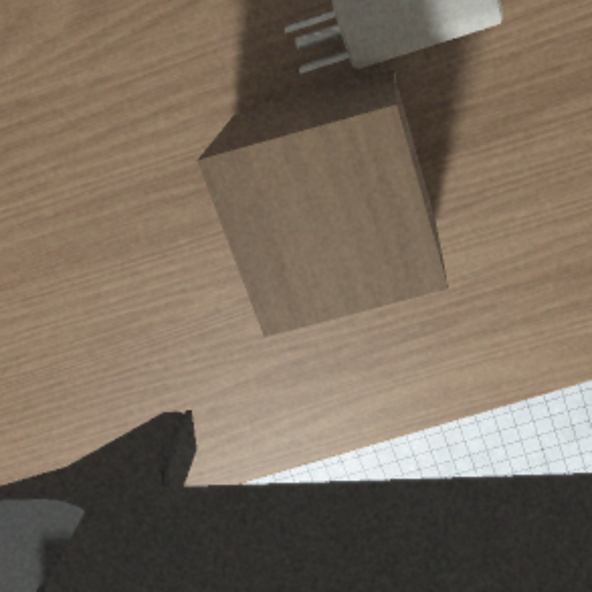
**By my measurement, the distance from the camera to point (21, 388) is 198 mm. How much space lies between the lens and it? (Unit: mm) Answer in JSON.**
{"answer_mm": 198}

